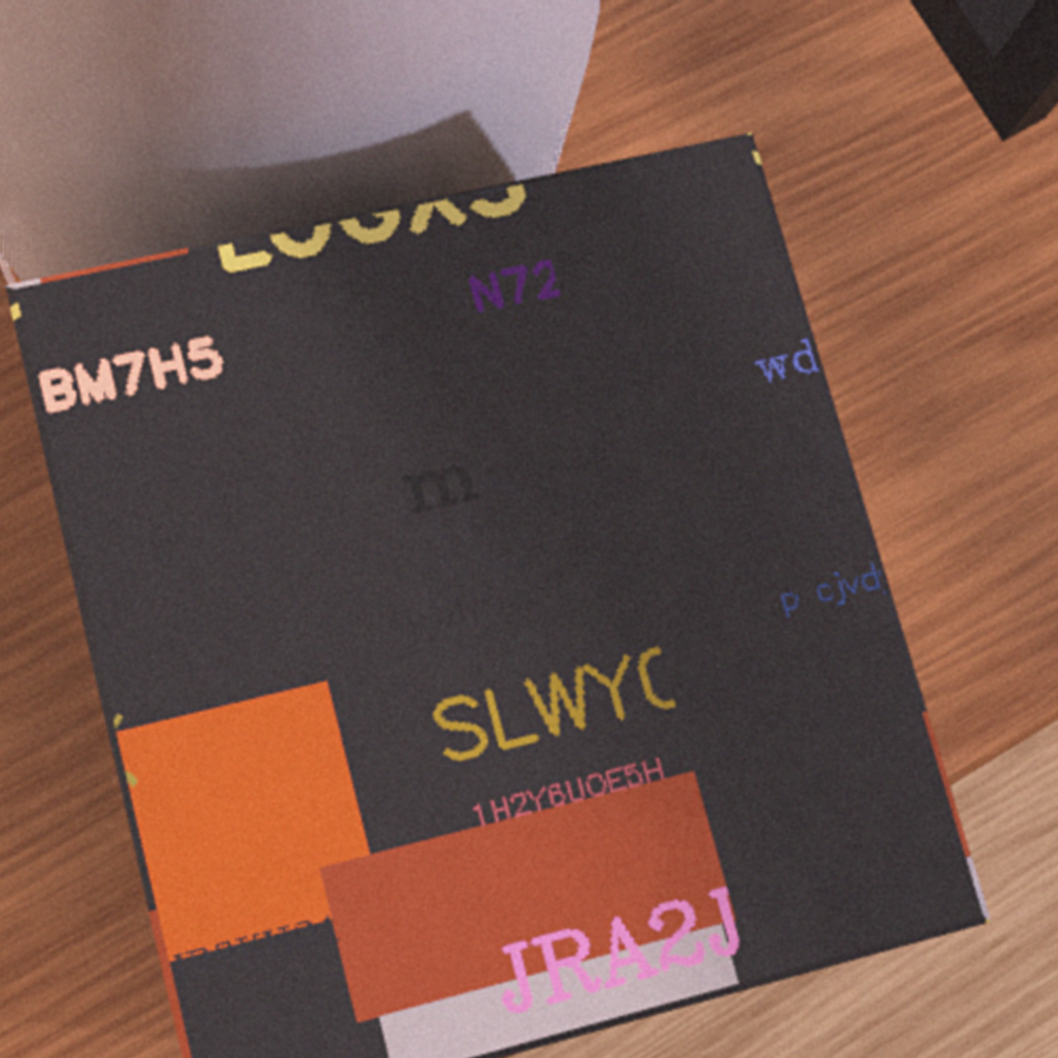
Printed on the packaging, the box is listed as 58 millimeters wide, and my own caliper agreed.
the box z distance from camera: 133 millimeters
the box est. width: 58 millimeters
